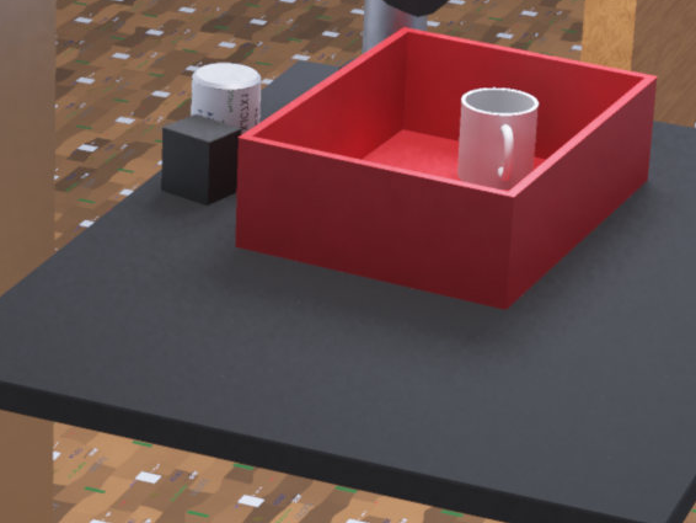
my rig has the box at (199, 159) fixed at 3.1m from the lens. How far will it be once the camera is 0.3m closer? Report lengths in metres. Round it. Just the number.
2.8
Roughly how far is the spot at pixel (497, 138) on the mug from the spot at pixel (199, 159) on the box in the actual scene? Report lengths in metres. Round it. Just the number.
0.3
